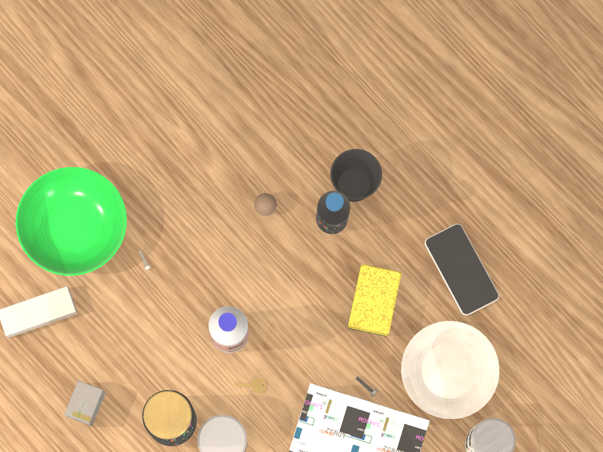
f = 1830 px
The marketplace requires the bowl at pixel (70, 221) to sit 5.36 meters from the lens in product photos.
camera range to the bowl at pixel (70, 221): 3.2 meters
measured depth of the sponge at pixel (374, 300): 3.15 meters
